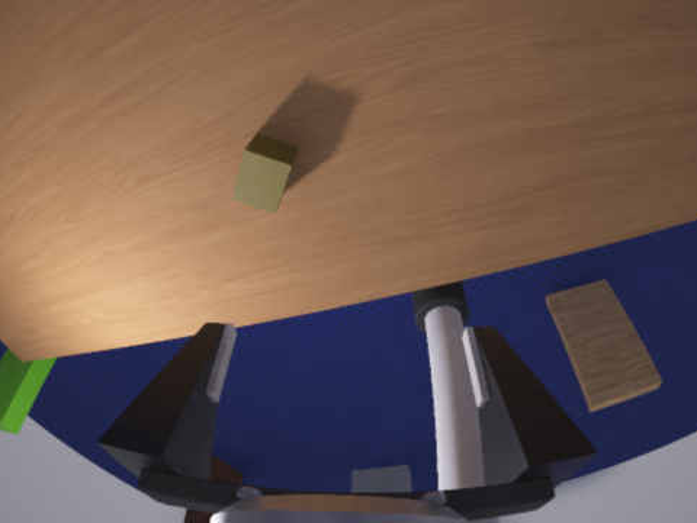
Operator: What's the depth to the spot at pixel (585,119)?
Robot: The depth is 39.2cm.
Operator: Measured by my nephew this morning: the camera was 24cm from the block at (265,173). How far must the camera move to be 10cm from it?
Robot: That would be 14cm.
